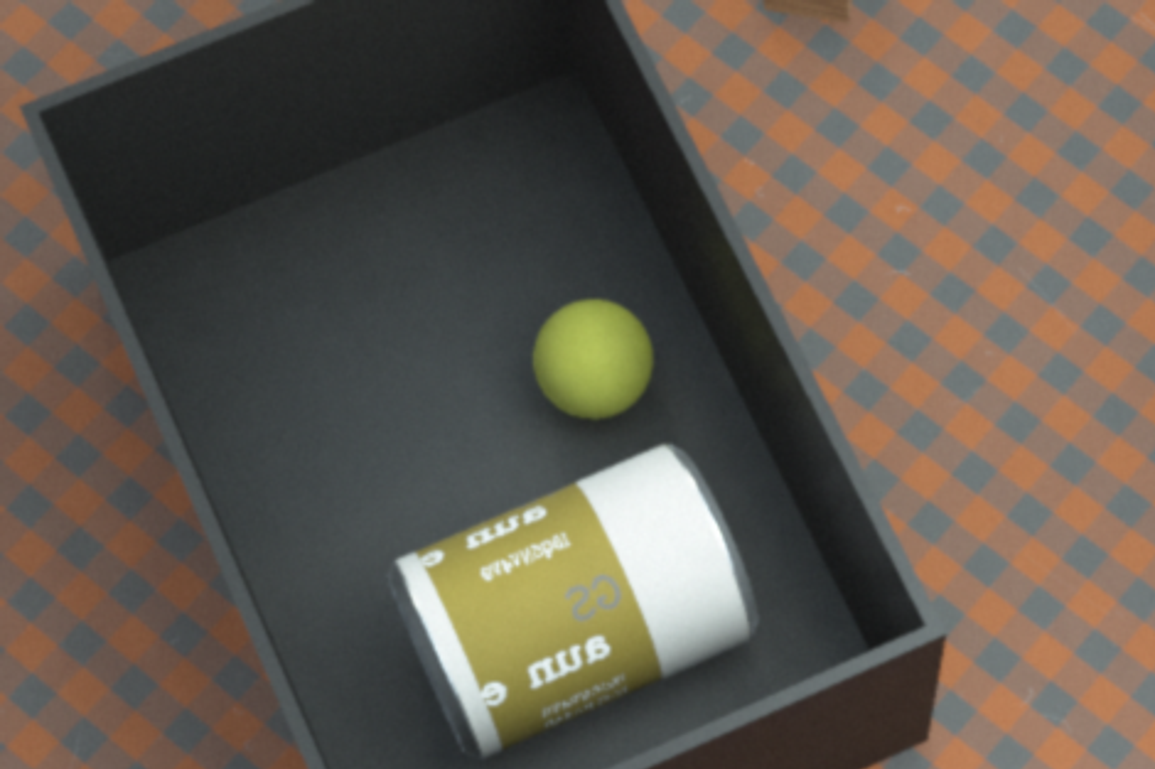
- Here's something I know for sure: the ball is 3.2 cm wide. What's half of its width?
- 1.6 cm
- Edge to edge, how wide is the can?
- 5.6 cm
